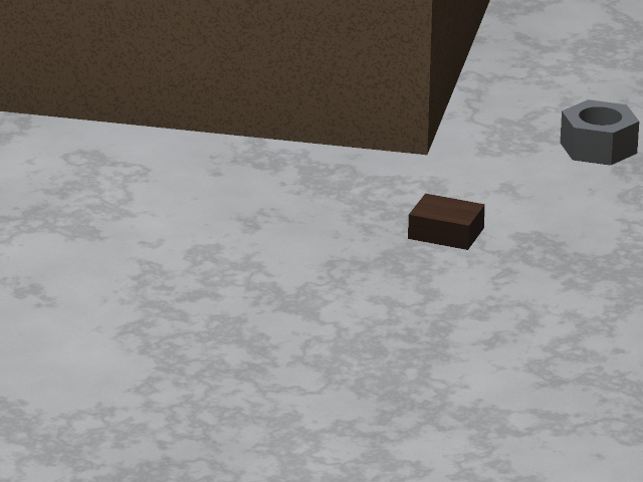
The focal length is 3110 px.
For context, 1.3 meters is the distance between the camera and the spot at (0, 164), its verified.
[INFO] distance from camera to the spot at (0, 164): 1.3 meters
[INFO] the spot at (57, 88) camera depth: 1.33 meters
